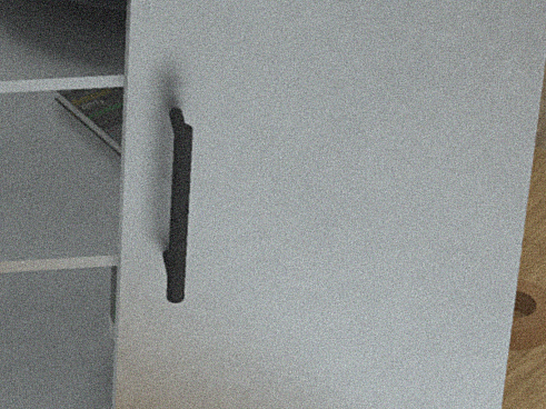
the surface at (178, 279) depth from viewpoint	2.01 m.
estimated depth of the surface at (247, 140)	2 m.
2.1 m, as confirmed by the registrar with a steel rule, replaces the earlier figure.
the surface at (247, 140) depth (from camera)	2.1 m.
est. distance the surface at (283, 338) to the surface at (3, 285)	0.25 m.
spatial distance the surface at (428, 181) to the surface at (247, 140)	0.13 m.
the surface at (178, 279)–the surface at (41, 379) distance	0.2 m.
